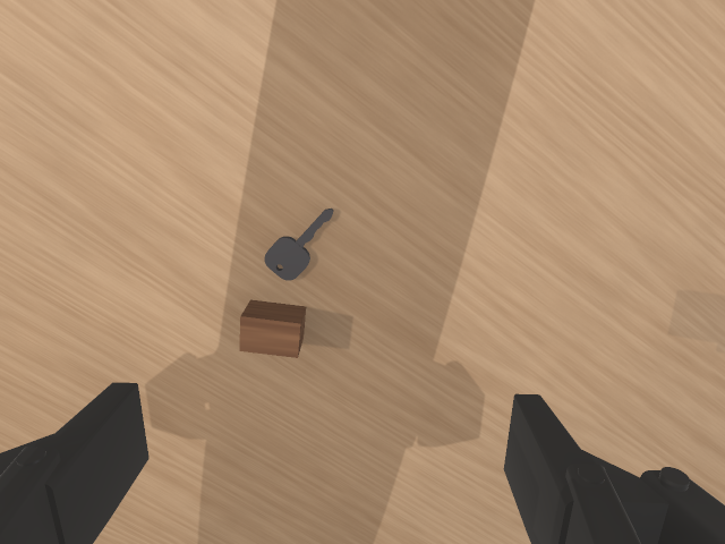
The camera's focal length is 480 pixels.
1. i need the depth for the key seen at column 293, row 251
roughly 27.2 centimeters
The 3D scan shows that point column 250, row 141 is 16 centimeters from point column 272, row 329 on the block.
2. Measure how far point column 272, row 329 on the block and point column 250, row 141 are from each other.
16 centimeters
